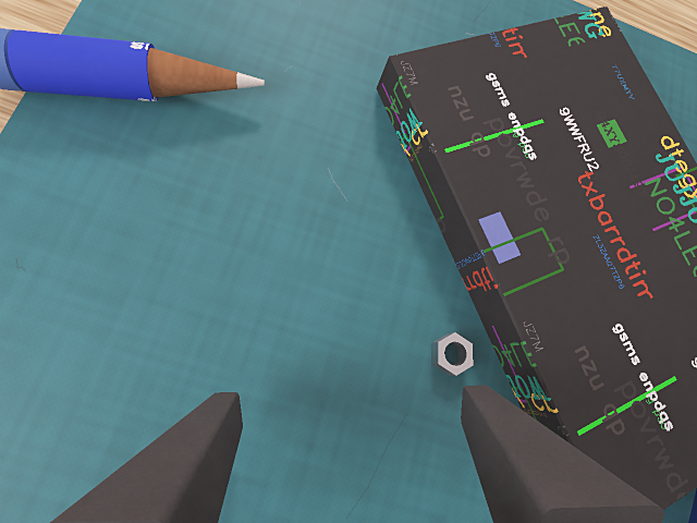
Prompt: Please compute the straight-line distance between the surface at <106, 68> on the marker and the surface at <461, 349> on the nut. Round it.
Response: 15 centimetres

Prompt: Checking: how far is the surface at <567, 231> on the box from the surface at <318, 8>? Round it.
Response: 14 centimetres

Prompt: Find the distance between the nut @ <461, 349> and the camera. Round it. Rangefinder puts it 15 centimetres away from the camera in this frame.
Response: 15 centimetres

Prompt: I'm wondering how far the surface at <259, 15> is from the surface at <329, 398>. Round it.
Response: 15 centimetres

